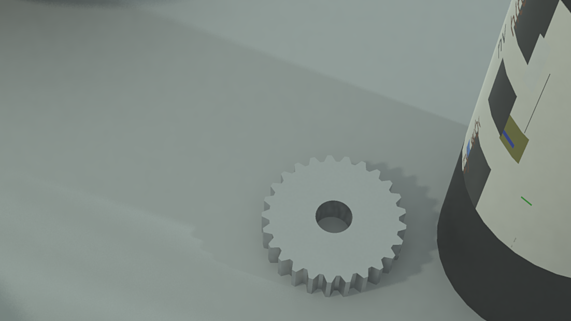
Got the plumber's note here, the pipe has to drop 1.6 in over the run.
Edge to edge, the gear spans 1.6 in.
